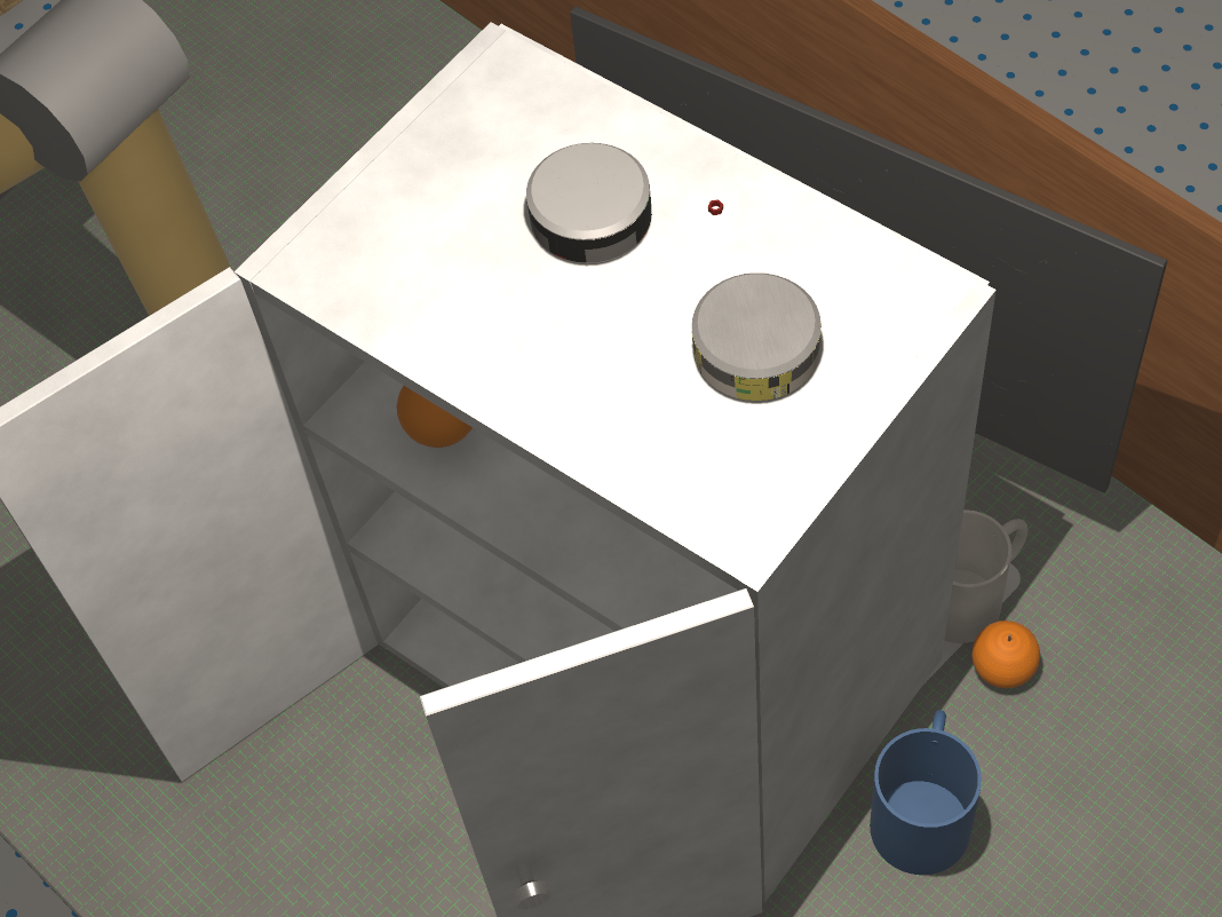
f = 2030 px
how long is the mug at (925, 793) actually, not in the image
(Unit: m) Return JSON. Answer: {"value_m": 0.13}
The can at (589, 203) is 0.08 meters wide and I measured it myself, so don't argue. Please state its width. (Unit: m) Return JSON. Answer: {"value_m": 0.08}
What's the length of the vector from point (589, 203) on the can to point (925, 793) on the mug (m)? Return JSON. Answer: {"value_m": 0.64}
